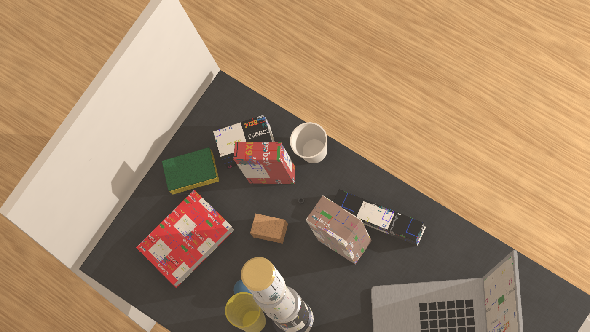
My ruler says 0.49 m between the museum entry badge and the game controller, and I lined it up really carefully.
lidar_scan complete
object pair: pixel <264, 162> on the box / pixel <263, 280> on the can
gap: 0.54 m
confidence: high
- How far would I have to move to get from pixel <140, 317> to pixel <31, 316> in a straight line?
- 0.48 m
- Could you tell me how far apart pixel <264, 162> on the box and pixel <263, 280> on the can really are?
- 0.54 m
